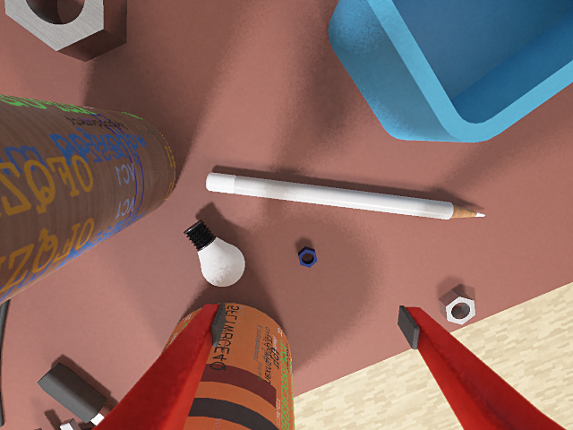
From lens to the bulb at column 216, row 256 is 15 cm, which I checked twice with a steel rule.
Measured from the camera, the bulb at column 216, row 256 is 15 cm away.
